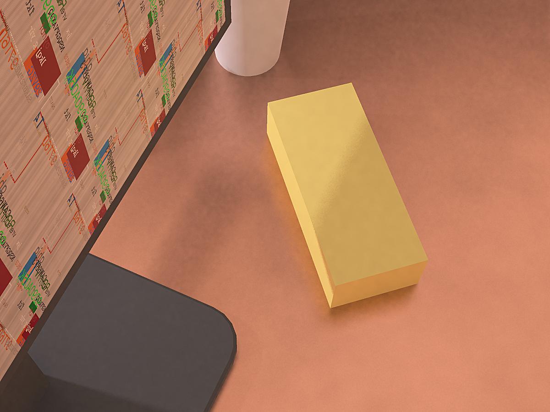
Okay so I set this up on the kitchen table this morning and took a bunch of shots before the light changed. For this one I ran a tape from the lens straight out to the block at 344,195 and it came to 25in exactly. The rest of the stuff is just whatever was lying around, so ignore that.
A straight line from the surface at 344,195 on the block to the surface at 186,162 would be 5.7in long.
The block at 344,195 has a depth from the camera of 25in.
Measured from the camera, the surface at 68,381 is 23.4in away.
